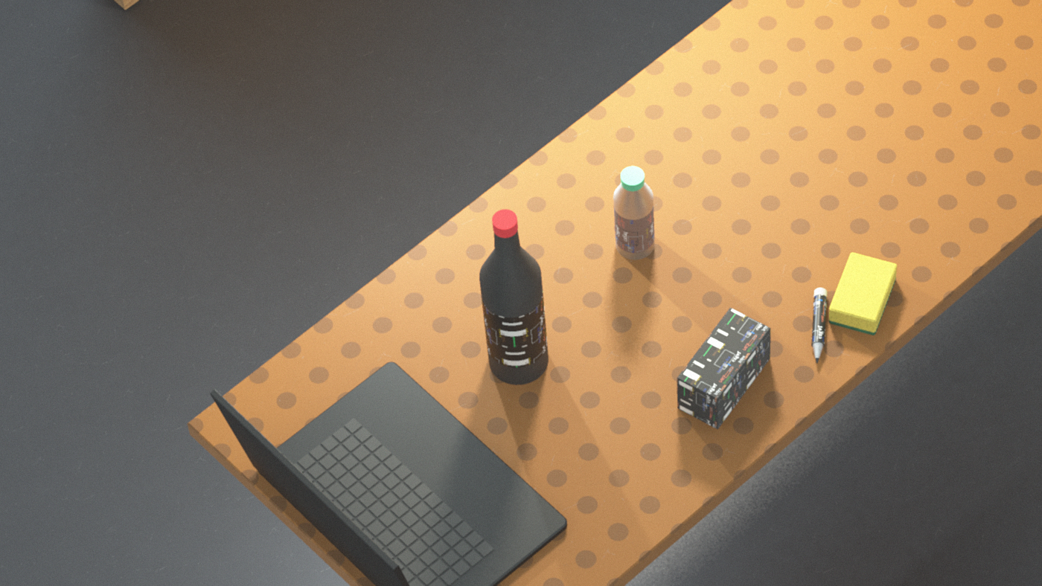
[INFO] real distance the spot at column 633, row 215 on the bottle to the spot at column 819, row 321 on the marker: 0.9 feet.
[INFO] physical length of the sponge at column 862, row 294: 0.3 feet.
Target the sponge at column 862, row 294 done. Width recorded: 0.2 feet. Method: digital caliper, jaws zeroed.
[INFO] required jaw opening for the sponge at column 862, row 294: 0.2 feet.
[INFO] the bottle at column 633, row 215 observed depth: 11.8 feet.
